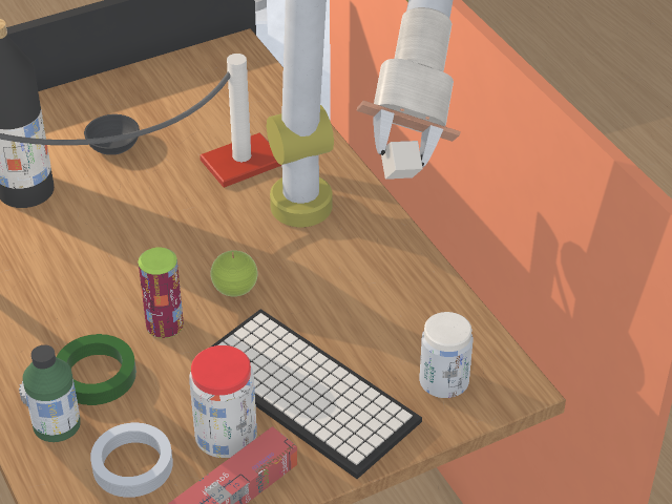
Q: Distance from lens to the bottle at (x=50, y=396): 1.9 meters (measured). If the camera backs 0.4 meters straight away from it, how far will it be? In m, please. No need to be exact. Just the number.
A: 2.3
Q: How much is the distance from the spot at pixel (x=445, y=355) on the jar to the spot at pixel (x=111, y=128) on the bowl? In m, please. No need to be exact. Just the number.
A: 0.8
